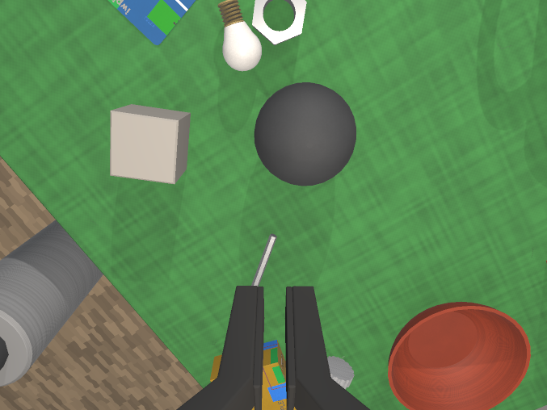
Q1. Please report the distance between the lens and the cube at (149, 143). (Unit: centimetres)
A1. 25.1 centimetres.

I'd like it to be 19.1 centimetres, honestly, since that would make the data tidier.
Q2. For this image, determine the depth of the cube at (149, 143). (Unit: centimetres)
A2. 25.1 centimetres.

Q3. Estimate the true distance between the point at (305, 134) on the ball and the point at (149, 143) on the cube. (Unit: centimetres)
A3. 10 centimetres.

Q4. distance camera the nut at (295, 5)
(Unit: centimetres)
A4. 24.7 centimetres.

